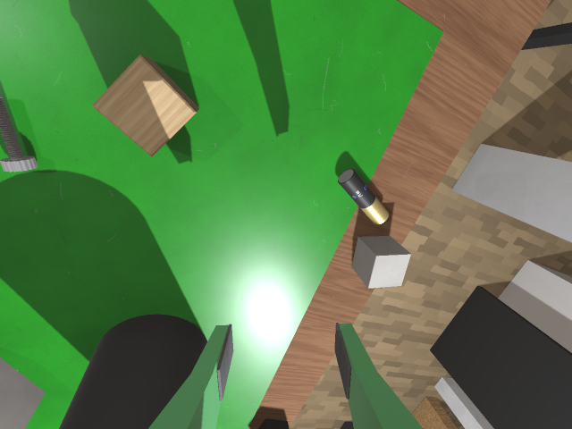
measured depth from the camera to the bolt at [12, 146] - 0.148 m
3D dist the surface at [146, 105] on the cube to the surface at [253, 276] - 0.145 m
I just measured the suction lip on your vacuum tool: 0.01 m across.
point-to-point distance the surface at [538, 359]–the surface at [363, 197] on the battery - 1.773 m
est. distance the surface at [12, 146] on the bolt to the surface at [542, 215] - 1.35 m
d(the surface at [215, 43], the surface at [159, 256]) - 0.145 m
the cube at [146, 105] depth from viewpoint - 0.134 m
